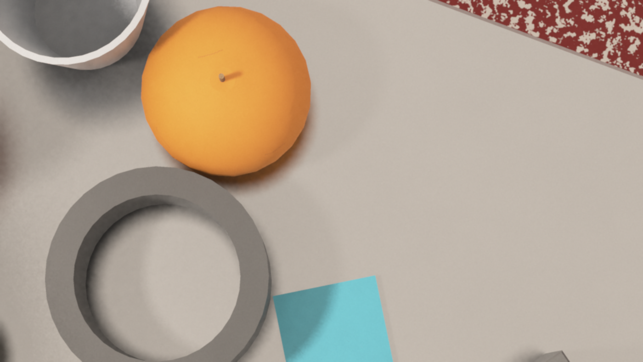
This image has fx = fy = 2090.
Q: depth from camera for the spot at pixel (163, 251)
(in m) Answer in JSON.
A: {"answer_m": 0.999}
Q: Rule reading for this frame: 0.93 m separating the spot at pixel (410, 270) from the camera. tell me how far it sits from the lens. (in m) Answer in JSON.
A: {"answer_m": 0.93}
